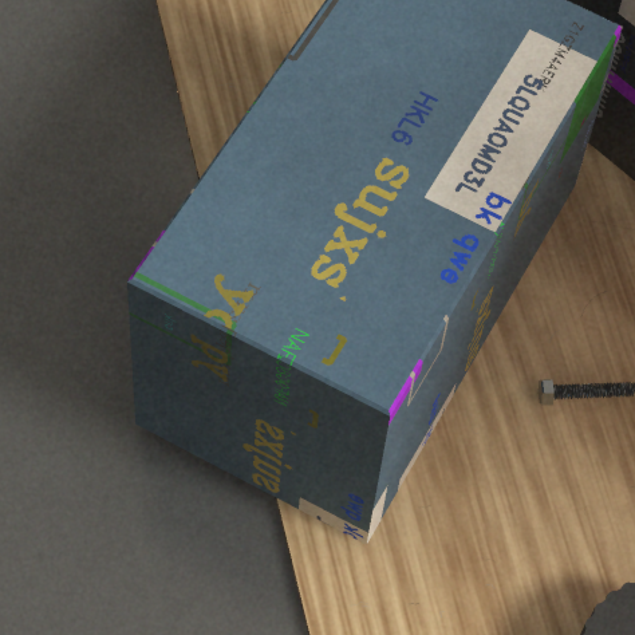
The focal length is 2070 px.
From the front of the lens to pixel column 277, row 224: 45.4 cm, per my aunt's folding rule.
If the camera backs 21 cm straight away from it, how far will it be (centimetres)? 66.4 cm
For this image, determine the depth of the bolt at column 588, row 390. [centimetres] around 51.4 cm
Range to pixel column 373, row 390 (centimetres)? around 43.6 cm
